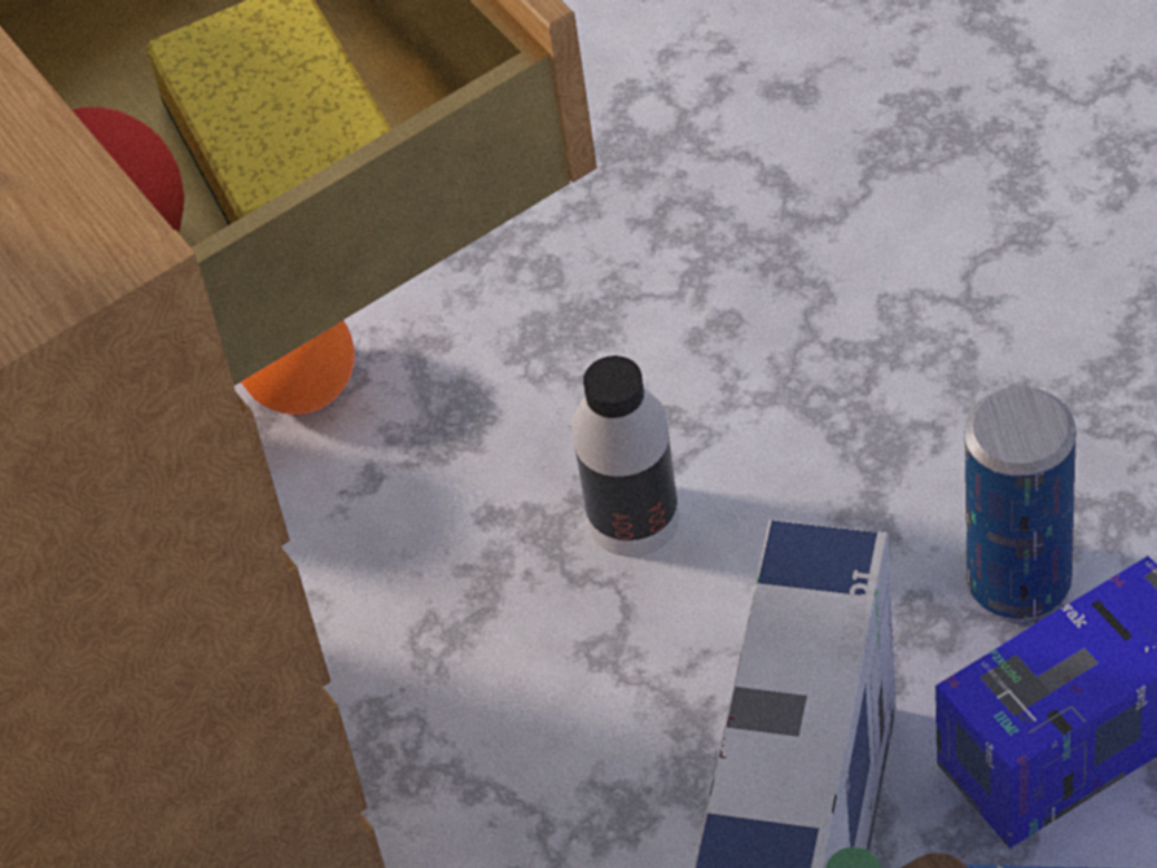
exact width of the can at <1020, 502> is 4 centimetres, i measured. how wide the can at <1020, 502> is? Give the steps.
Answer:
Actual span = 4.0 cm (your figure)
There's nothing to calculate: the width is 4.0 cm.
